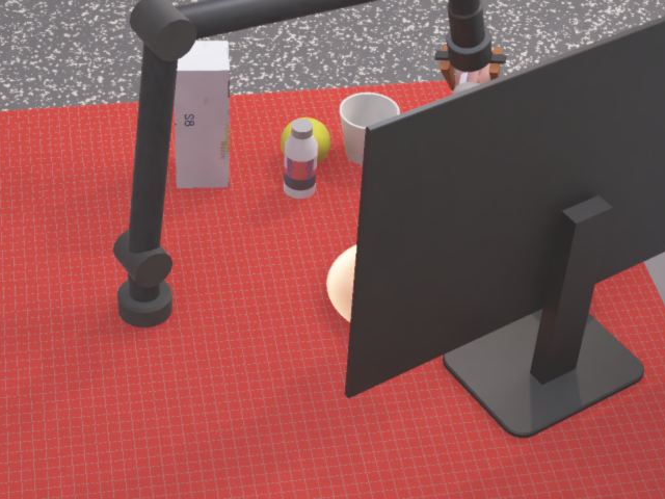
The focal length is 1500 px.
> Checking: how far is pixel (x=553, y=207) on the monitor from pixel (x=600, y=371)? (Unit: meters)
0.3 meters.
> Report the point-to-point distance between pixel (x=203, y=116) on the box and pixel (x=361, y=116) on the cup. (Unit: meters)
0.27 meters.
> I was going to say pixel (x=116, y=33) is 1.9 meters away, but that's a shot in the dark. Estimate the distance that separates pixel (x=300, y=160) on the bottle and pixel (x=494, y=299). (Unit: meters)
0.45 meters.
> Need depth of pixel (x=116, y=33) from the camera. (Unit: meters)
3.86 meters.
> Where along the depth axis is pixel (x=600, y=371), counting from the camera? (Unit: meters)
1.89 meters.
